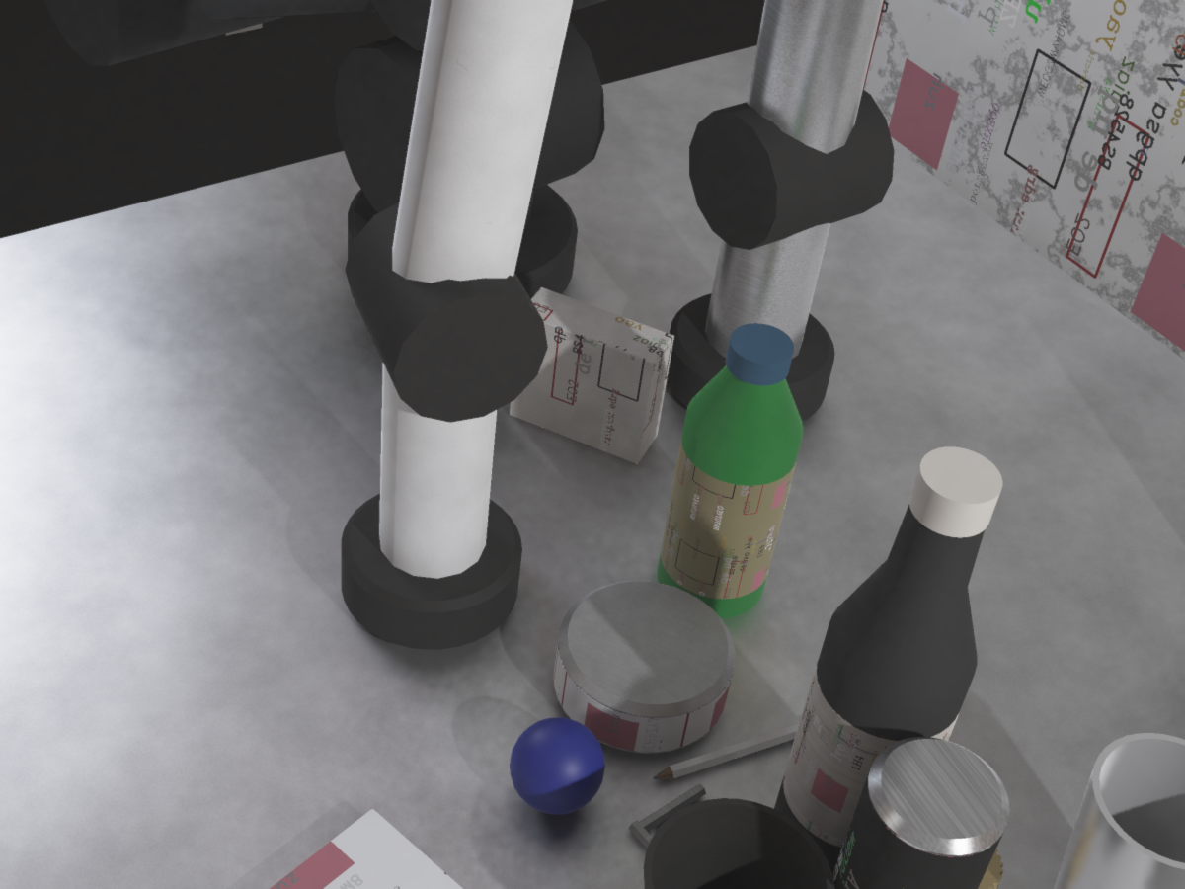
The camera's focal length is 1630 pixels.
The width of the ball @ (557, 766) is 4 cm.
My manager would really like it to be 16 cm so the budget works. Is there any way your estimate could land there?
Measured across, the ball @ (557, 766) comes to 4 cm.
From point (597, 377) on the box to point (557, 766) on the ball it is 25 cm.
